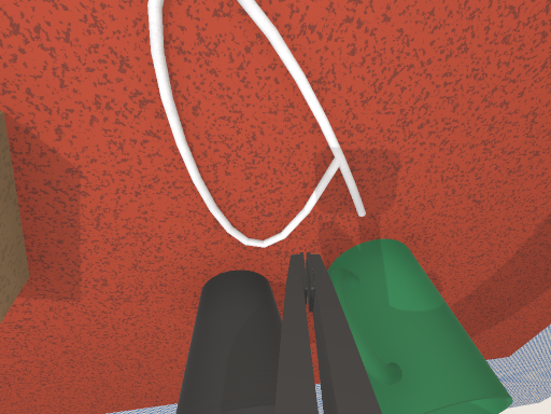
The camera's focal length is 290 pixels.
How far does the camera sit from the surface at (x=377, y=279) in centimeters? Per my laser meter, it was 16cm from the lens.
16
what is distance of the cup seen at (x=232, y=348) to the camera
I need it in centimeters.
13.5
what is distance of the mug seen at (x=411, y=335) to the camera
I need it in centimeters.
13.4
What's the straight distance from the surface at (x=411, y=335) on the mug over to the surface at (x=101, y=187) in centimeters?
15.7
